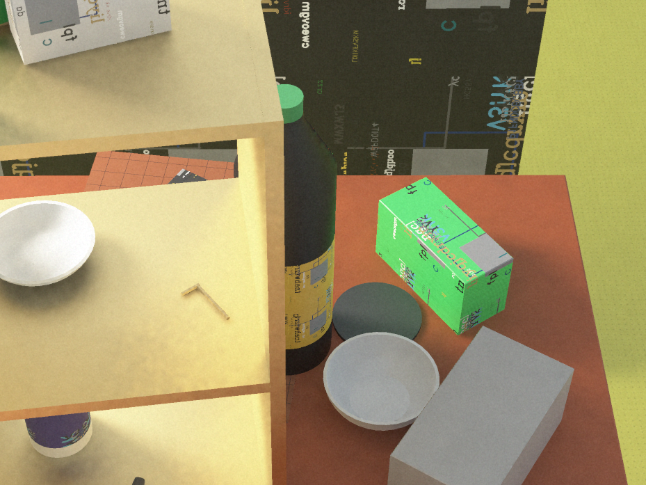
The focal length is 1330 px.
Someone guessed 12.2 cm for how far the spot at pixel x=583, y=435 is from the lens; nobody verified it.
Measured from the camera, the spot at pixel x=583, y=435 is 123 cm away.
